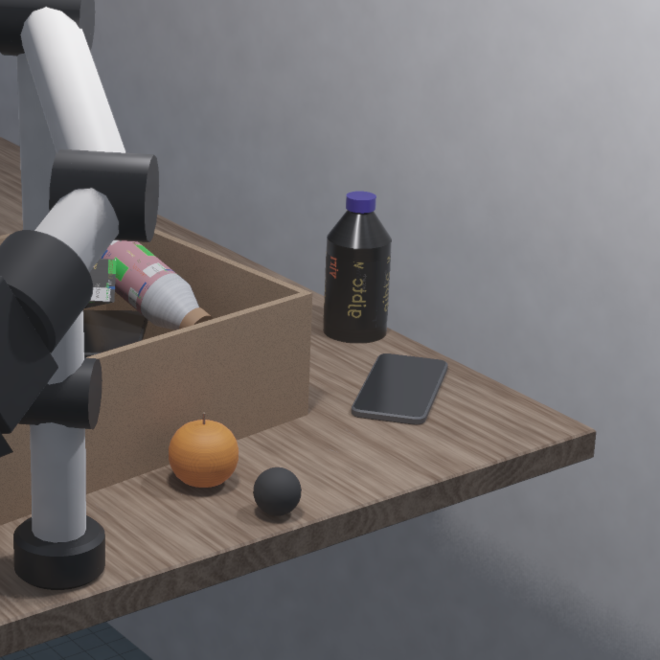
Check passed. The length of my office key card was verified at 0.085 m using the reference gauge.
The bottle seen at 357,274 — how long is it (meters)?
0.15

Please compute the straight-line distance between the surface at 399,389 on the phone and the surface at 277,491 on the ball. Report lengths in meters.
0.29

